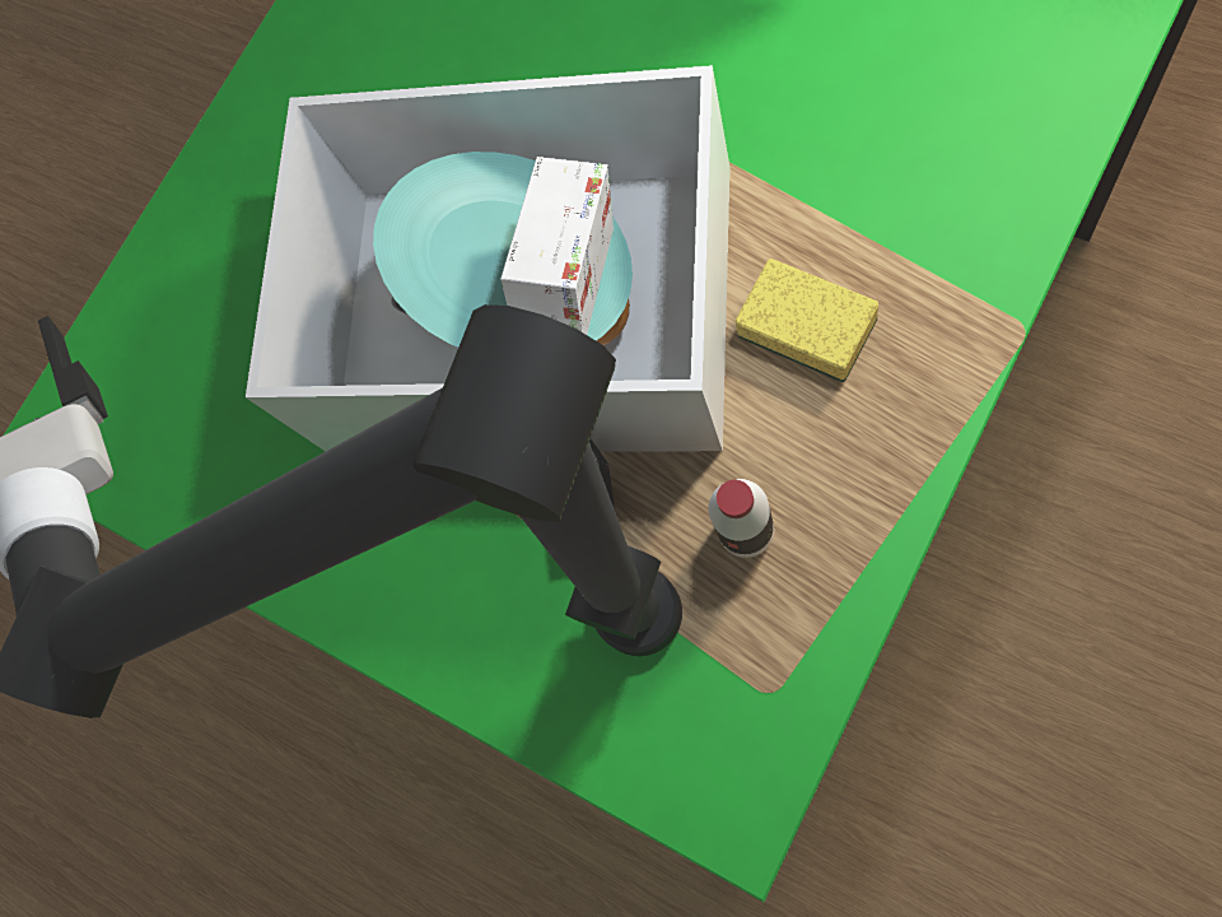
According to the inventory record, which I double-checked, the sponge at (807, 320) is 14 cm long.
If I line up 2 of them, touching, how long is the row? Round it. 28 cm.
